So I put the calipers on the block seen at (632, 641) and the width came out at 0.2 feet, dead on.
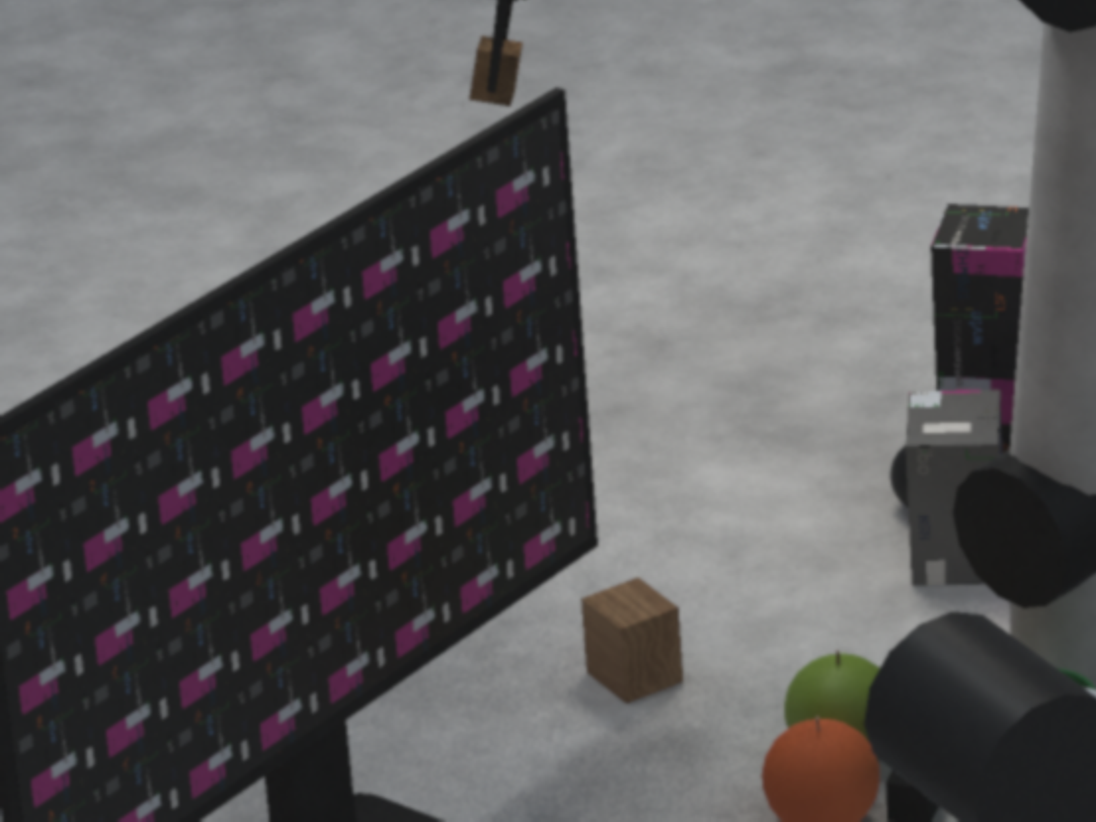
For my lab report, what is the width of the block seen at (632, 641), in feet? 0.2 feet
